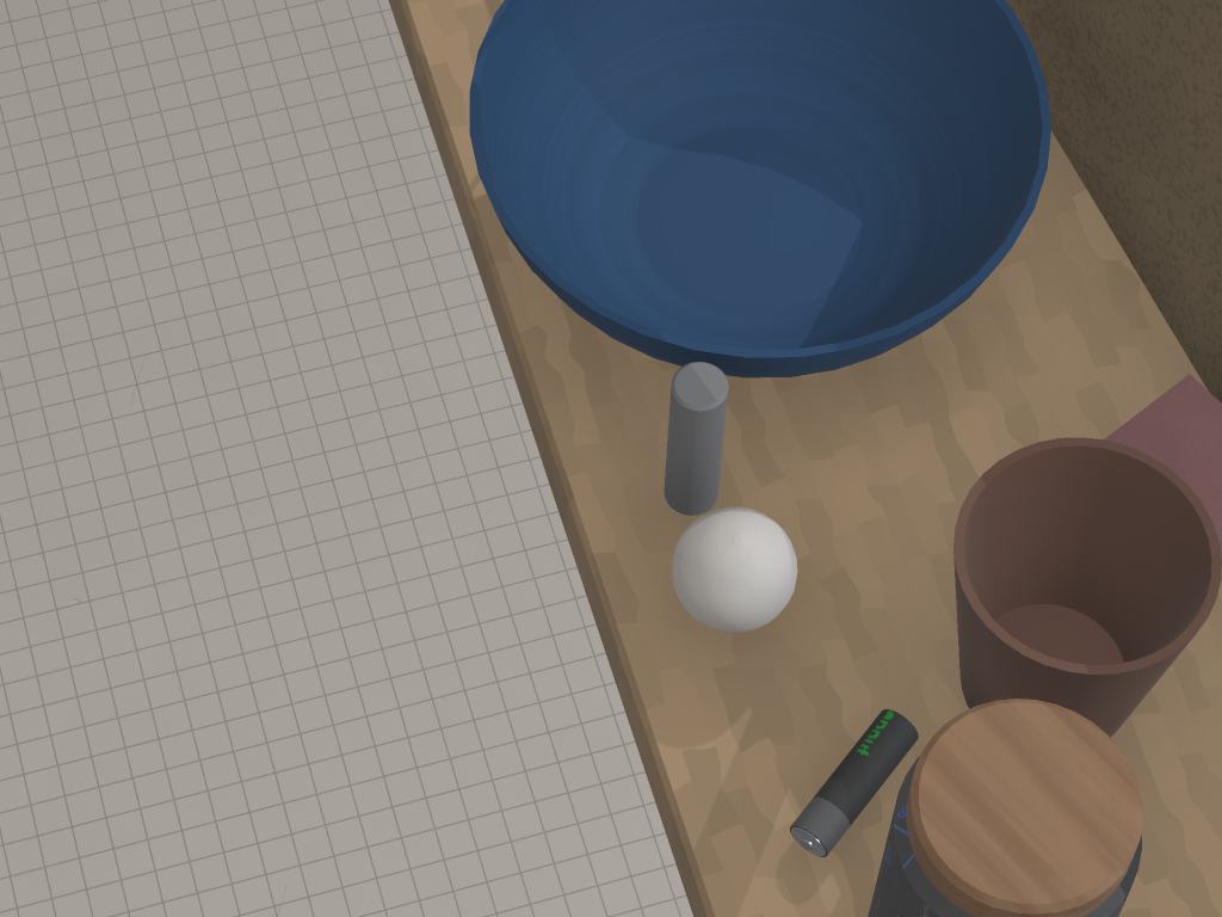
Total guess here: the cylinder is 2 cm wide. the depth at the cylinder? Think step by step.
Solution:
Actual span ≈ 1.7 cm
Edges: (668, 436), (722, 441)
Span in pixels = √((722 - 668)² + (441 - 436)²) = 54 px
Focal length ≈ 3090 px
Distance from the camera = focal length × actual span / span in pixels = 3090 × 1.7 / 54 = 97.3 cm
